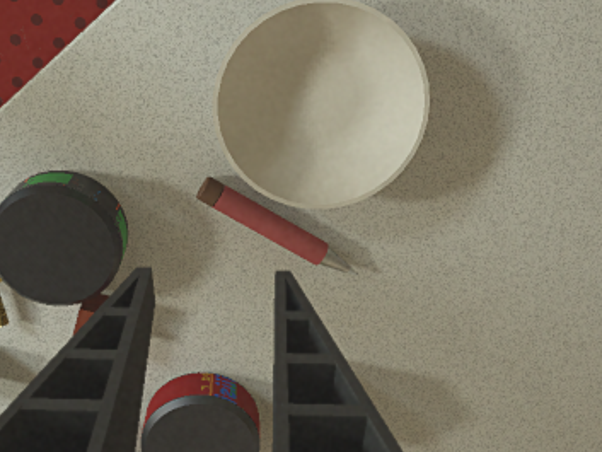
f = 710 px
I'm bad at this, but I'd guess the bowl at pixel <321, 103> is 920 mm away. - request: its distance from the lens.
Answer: 448 mm
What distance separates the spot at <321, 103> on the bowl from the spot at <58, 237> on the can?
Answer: 185 mm
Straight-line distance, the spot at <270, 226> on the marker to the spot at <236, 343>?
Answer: 104 mm
